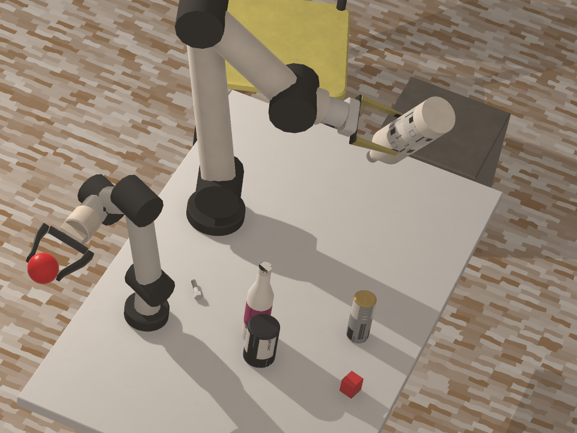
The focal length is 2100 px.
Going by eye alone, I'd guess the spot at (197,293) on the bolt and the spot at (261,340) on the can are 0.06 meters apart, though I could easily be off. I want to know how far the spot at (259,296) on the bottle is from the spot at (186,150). approximately 1.83 meters
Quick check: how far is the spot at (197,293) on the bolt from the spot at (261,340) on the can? approximately 0.26 meters
